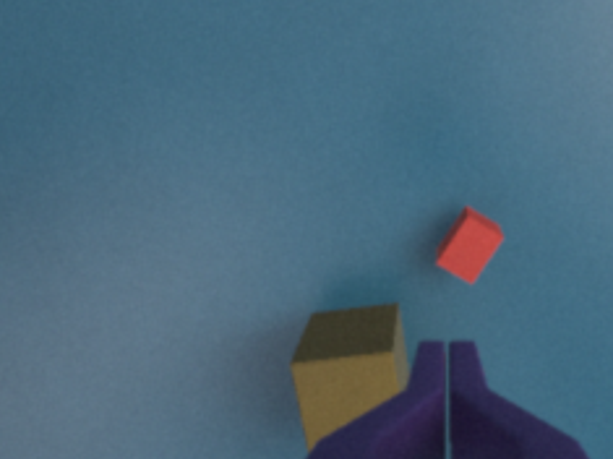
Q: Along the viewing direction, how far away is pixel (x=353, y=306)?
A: 30.5 cm
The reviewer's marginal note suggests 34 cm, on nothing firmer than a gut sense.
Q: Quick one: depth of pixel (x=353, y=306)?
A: 30.5 cm
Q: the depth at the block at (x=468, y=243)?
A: 26.6 cm
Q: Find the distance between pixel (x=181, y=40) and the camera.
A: 28.3 cm
